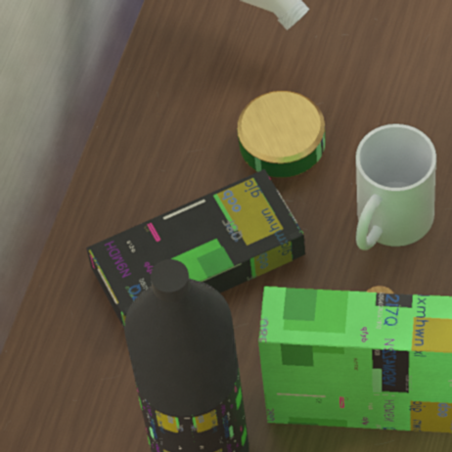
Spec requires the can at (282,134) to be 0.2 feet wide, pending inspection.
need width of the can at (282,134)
0.3 feet
